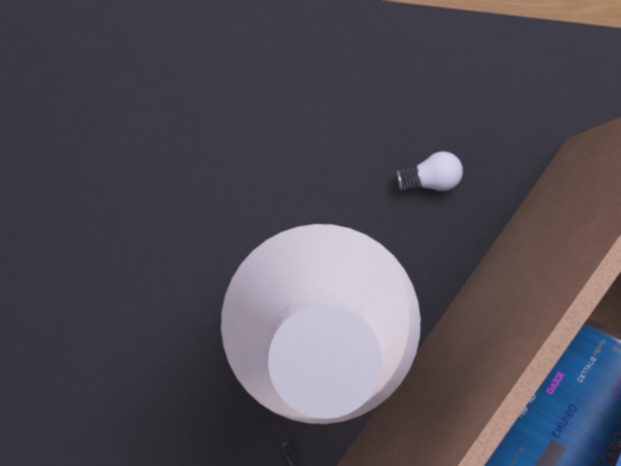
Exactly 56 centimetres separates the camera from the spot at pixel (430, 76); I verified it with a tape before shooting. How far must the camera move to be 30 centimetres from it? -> 26 centimetres
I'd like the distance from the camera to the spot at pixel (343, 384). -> approximately 25.6 centimetres
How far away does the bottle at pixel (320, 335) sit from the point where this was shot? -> approximately 25.6 centimetres
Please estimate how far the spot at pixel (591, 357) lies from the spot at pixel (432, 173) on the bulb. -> approximately 13.7 centimetres
